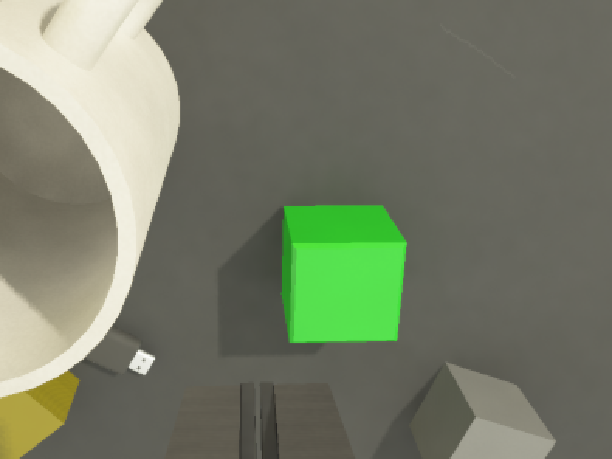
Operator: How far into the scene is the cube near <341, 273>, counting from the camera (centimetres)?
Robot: approx. 18 cm
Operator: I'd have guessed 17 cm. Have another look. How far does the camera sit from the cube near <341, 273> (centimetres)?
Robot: approx. 18 cm
